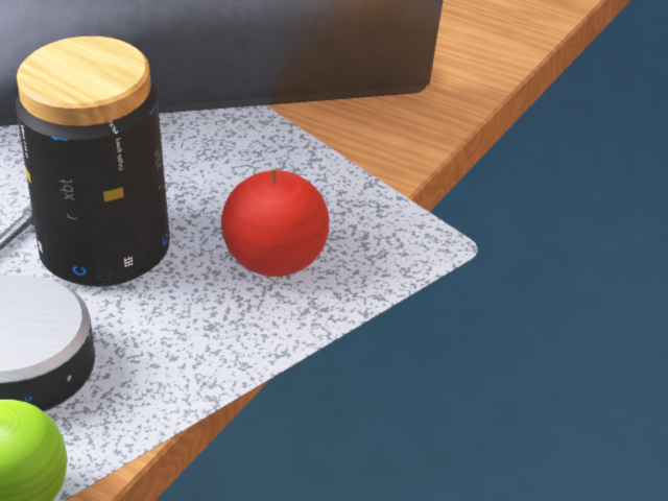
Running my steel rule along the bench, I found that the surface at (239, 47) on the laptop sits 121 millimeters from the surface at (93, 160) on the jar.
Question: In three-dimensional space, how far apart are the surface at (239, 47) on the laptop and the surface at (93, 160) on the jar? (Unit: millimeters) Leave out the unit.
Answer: 121

